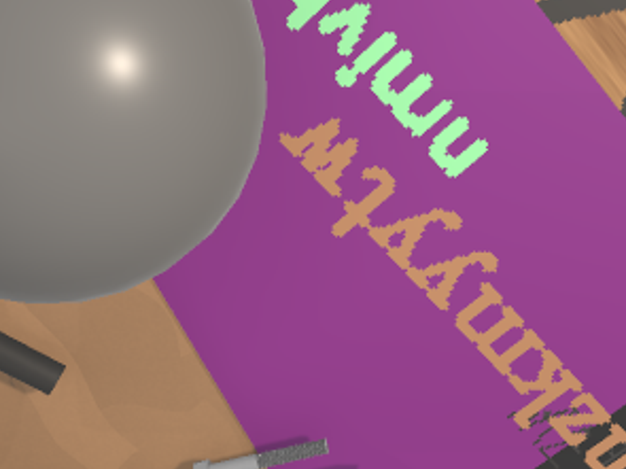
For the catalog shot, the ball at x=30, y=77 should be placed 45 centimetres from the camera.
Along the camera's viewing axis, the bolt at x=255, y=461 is 14 centimetres out.
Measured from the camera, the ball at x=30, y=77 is 7 centimetres away.
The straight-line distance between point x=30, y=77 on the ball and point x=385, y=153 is 7 centimetres.
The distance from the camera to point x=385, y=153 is 13 centimetres.
